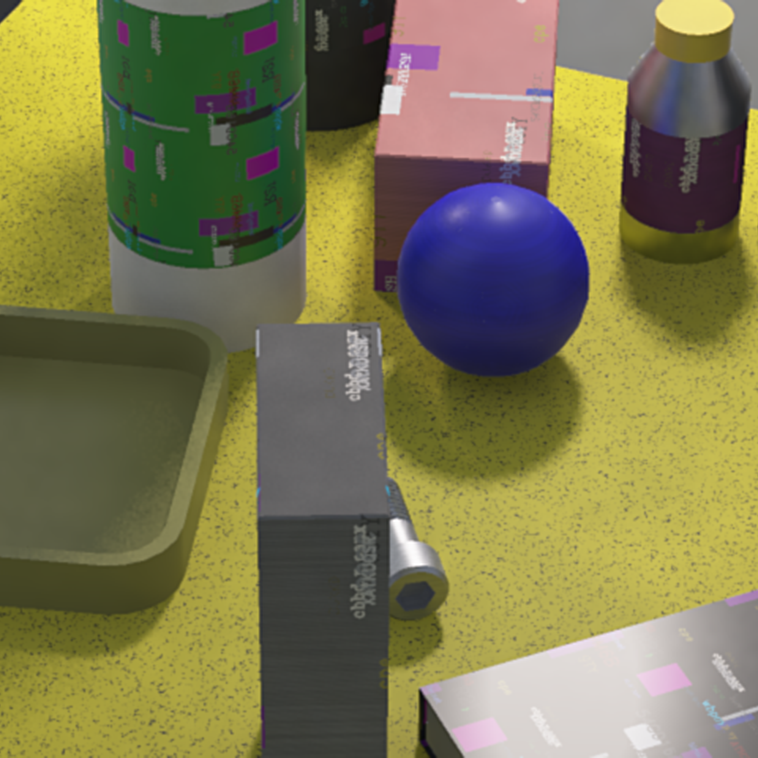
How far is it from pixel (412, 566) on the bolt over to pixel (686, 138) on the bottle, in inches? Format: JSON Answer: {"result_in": 9.5}
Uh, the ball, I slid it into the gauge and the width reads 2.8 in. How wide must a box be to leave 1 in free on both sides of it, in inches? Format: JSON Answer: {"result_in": 4.8}
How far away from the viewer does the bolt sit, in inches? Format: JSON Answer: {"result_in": 43.5}
